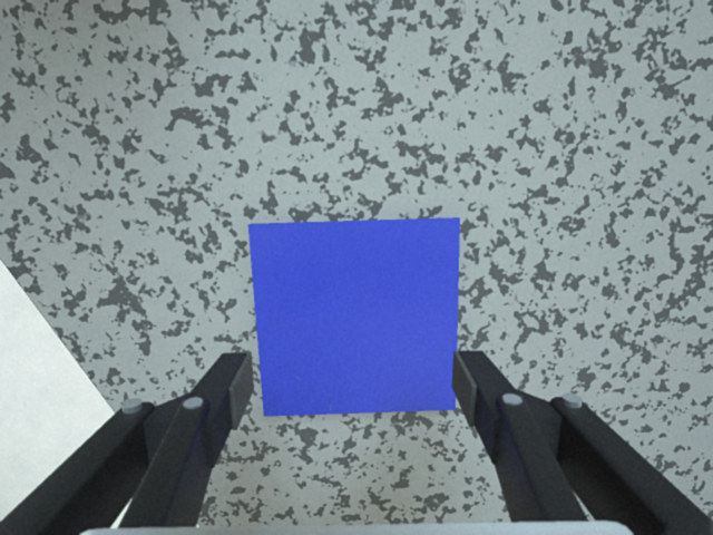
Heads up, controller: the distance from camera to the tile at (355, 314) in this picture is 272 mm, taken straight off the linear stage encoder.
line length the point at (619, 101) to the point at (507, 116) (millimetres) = 65
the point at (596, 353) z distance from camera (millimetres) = 285
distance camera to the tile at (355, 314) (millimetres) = 272
